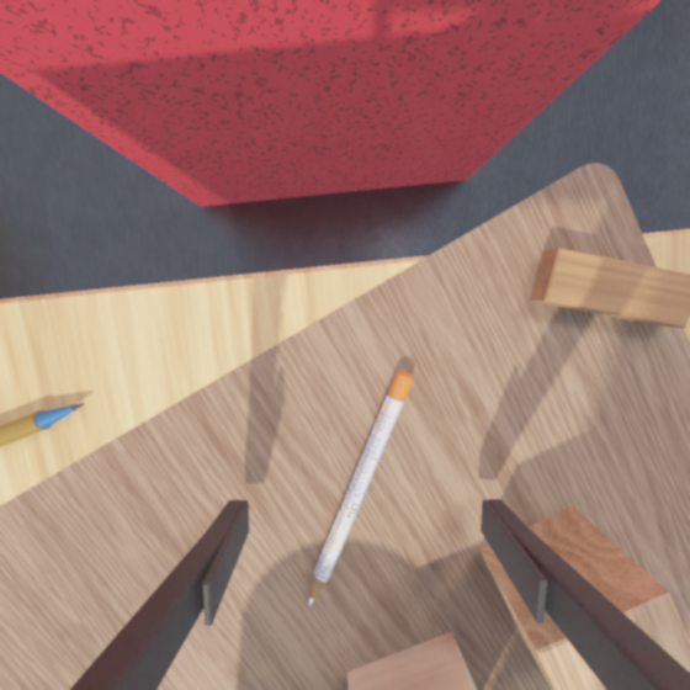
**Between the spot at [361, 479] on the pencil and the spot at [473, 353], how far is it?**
I'd say 72mm.

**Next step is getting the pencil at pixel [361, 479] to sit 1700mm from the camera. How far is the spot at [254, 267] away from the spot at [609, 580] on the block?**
Looks like 1065mm.

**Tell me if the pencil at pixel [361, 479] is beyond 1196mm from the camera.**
no

